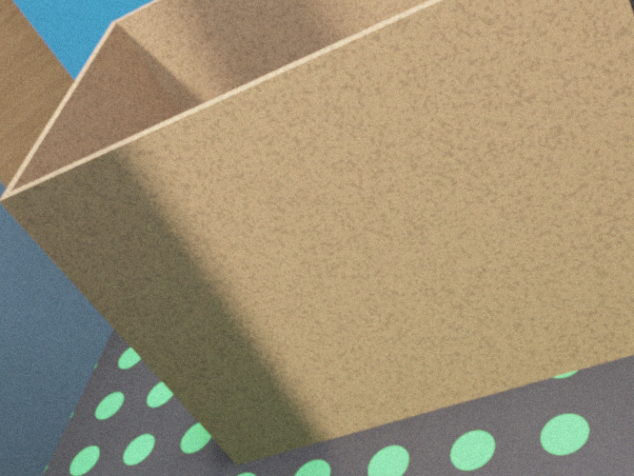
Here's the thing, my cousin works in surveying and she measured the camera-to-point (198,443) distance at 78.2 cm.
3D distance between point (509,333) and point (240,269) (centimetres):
18.7
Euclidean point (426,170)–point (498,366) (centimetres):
17.3
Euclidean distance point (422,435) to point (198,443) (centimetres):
21.9
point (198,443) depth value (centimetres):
78.2
